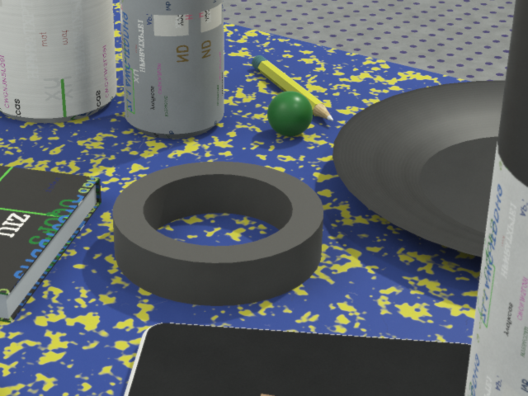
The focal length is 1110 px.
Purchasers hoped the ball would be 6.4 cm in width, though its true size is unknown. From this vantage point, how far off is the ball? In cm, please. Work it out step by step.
Physical span ≈ 2.7 cm
Opposite edges: (267, 113), (312, 113)
Span in pixels = 312 − 267 = 45 px
Distance from the camera = focal length × physical span ÷ span in pixels = 1110 × 2.7 ÷ 45 = 66.6 cm
